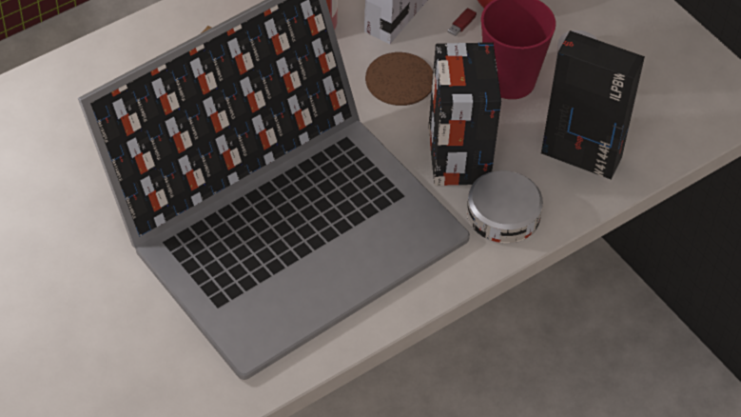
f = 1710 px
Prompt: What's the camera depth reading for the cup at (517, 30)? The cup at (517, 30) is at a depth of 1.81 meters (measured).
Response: It's 1.81 meters.

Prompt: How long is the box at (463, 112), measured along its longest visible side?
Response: It's 0.15 meters long.

